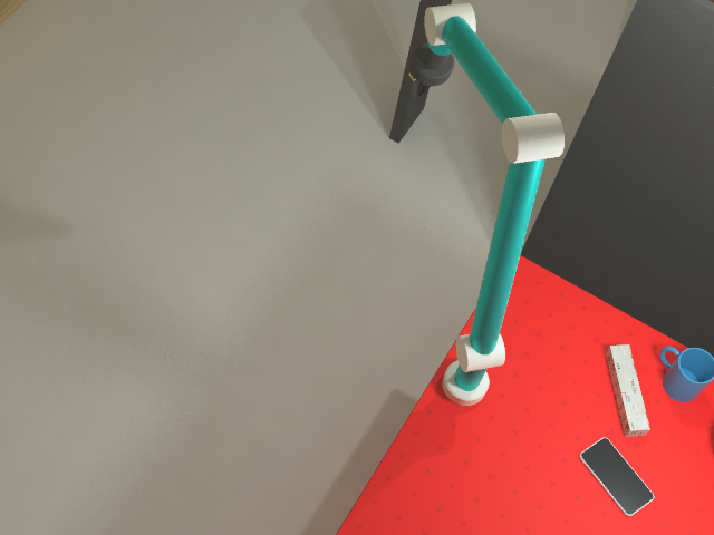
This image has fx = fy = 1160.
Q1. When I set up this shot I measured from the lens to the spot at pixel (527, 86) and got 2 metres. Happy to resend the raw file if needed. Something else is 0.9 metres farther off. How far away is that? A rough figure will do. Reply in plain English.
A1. That would be 2.9 metres.

